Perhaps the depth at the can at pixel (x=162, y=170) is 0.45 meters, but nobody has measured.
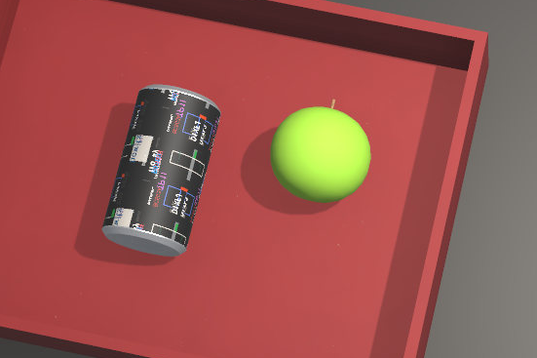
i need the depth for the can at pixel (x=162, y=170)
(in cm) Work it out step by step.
Actual size ≈ 12.9 cm
Edge pixels: (140, 251), (183, 88)
Apparent size = √((183 − 140)² + (251 − 88)²) = 169 px
Focal length ≈ 1570 px
Depth = focal length × actual size ÷ apparent size = 1570 × 12.9 ÷ 169 = 119.8 cm
